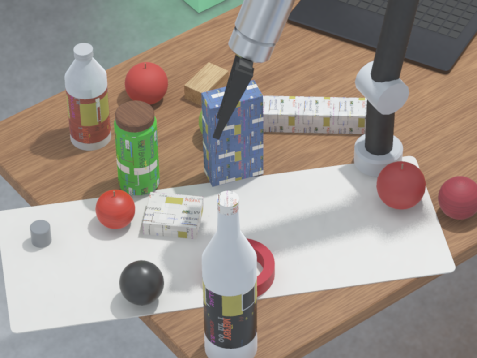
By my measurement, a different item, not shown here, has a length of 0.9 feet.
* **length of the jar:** 0.5 feet.
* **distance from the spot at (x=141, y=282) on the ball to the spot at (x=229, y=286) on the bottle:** 0.7 feet.
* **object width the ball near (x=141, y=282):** 0.2 feet.
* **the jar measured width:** 0.2 feet.
